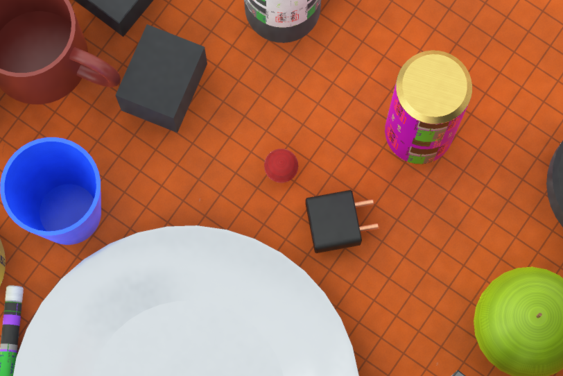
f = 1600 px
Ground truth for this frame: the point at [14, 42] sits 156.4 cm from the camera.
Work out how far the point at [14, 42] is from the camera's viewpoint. 156.4 cm
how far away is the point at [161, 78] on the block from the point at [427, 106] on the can 26.9 cm
